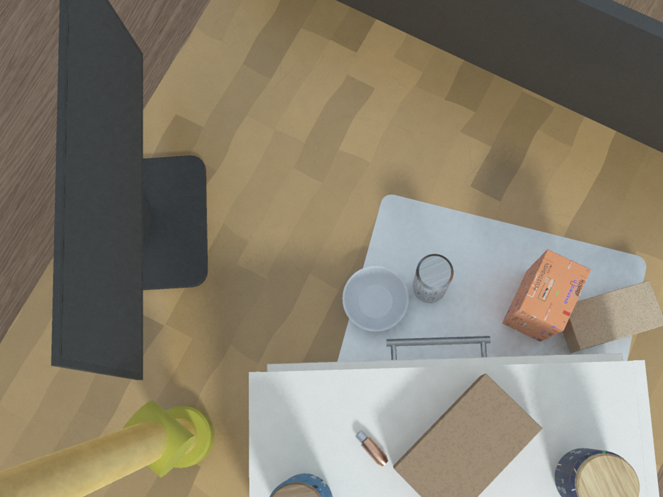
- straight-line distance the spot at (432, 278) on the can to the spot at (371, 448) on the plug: 25.3 centimetres.
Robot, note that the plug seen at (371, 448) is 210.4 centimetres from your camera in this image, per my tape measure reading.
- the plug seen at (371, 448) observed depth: 210.4 centimetres.
